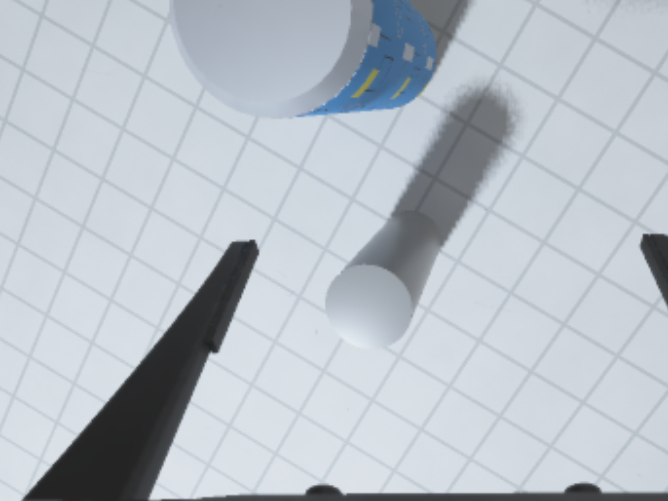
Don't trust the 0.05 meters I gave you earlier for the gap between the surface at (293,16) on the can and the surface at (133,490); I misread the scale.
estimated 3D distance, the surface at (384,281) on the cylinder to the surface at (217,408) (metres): 0.19
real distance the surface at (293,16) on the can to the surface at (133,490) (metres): 0.1
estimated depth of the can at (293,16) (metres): 0.12
